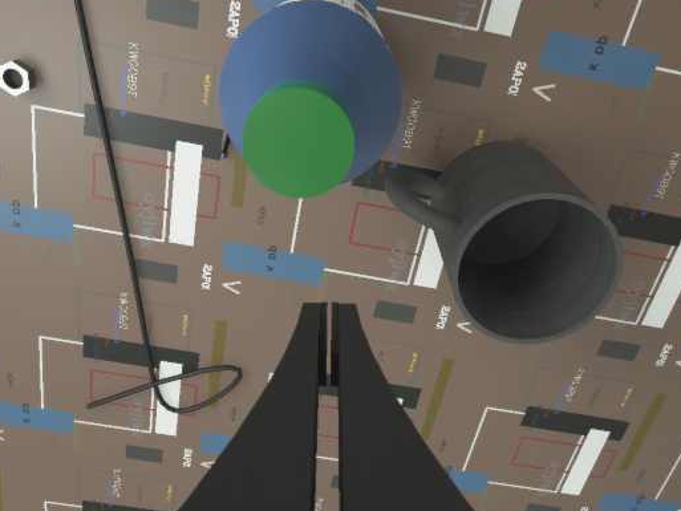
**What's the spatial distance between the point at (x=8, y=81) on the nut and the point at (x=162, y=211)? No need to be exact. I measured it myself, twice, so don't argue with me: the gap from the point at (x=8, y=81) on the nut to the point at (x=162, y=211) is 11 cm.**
11 cm

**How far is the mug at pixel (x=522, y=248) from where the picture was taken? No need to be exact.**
approx. 39 cm

